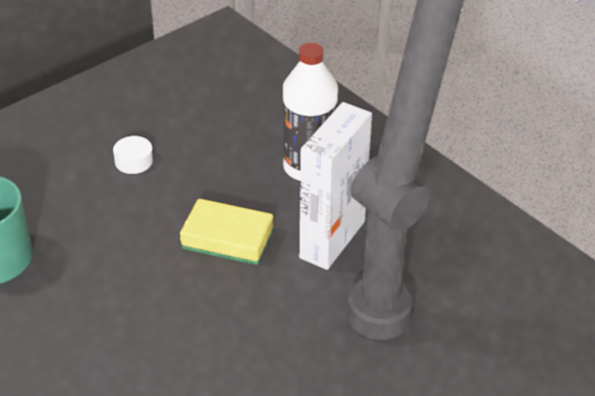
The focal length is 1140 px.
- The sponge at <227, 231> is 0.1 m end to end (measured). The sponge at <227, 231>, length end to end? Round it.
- 0.1 m
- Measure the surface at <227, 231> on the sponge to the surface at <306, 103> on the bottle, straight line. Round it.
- About 0.2 m
